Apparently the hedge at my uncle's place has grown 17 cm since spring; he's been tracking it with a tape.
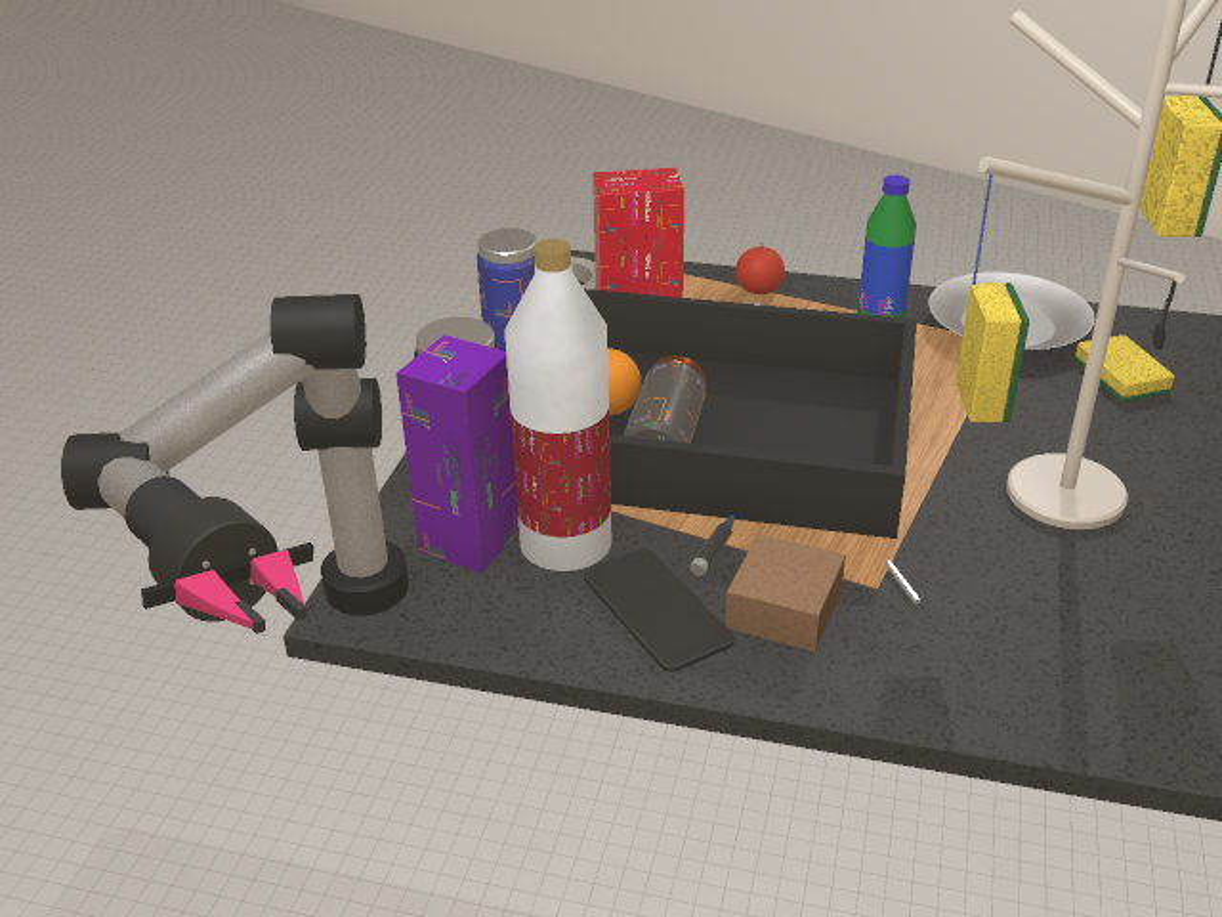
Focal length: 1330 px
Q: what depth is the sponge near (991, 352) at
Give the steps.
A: Actual size ≈ 11.8 cm
Endpoints: (981, 421), (1003, 283)
Apparent size = √((1003 − 981)² + (421 − 283)²) = 140 px
Depth = focal length × actual size / apparent size = 1330 × 11.8 / 140 = 112.1 cm
